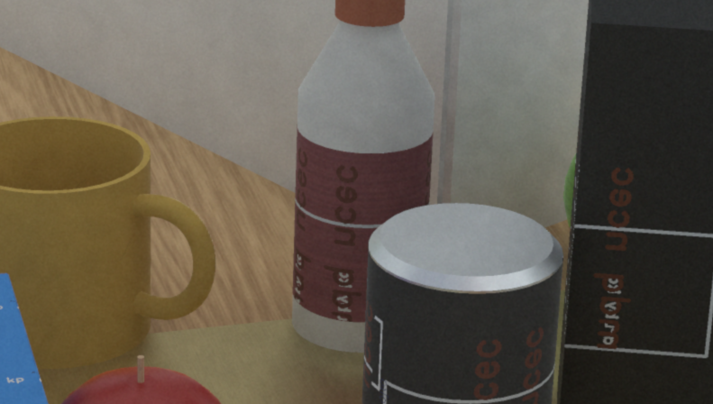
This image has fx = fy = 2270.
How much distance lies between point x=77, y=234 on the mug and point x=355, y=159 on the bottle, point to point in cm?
Approximately 12.3 centimeters.
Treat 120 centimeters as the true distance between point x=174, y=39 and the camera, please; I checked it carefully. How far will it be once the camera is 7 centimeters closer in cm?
That comes to 113 centimeters.
